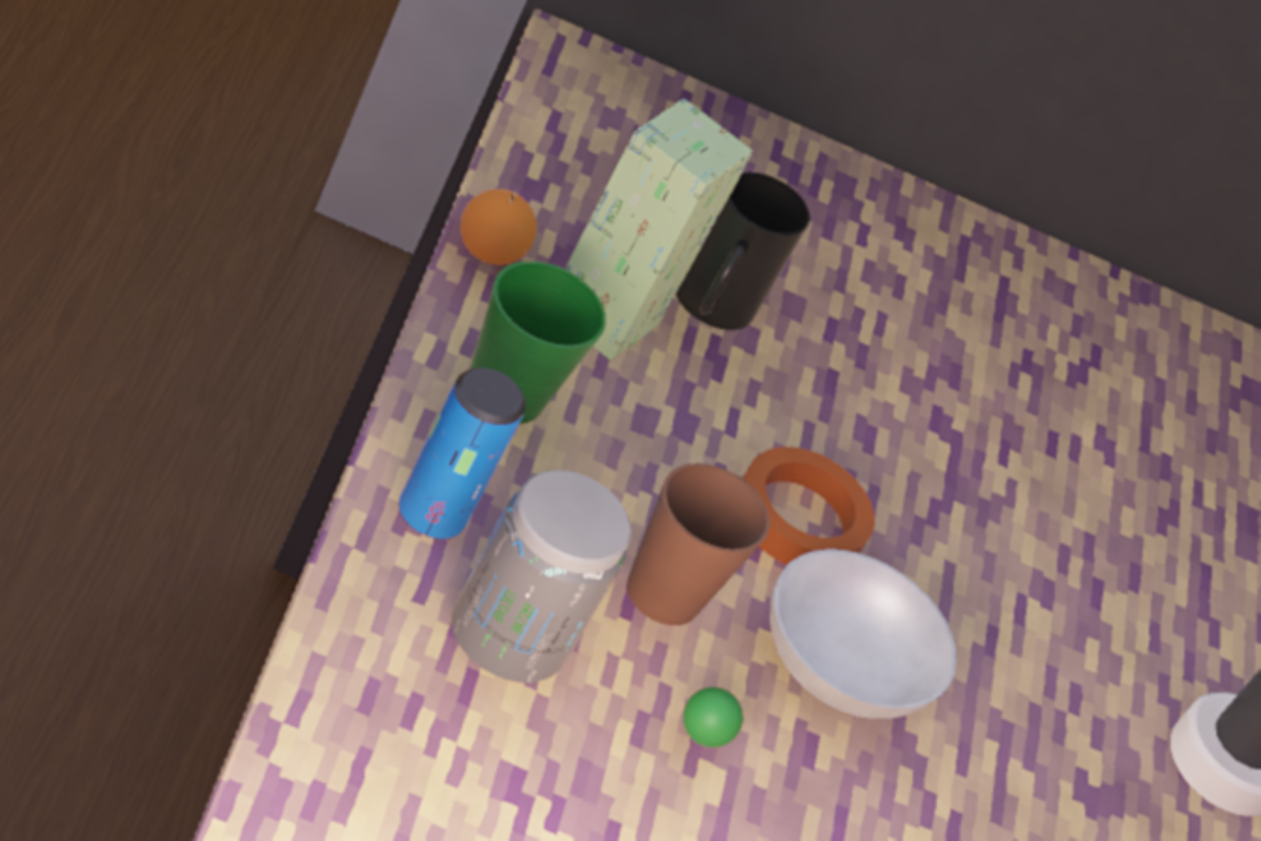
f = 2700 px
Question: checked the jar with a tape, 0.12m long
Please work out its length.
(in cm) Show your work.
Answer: Real size ≈ 12.0 cm, as given
There's nothing to calculate: the length is 12.0 cm.
